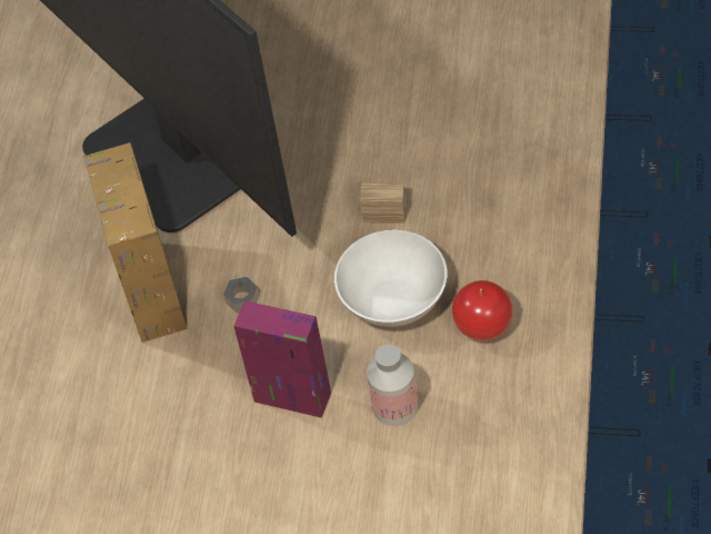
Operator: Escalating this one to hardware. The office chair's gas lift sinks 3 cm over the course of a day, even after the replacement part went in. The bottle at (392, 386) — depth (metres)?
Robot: 2.05 m
